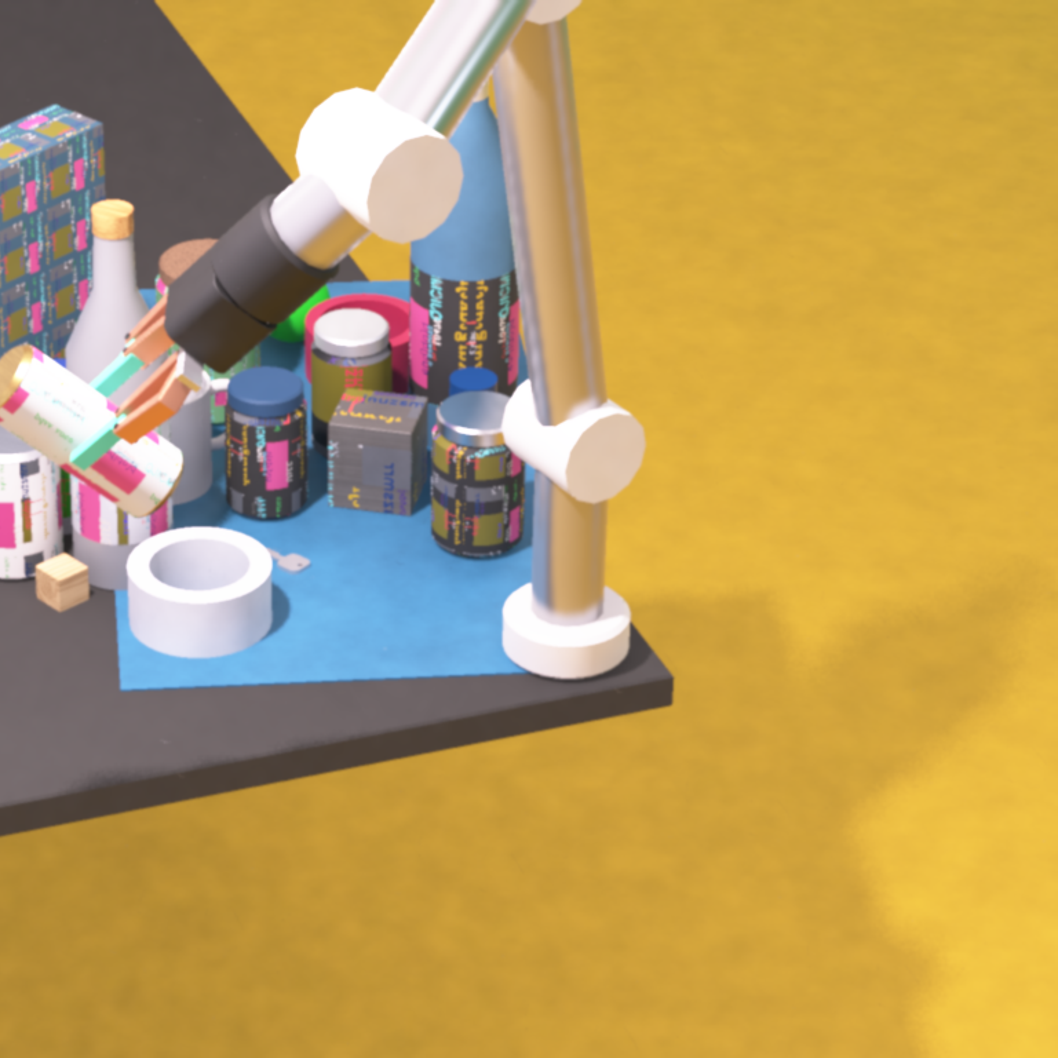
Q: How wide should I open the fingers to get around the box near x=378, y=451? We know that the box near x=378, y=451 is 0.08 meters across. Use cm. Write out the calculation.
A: Physical span = 8.0 cm (from the question)
No estimate is needed, so the answer is 8.0 cm.
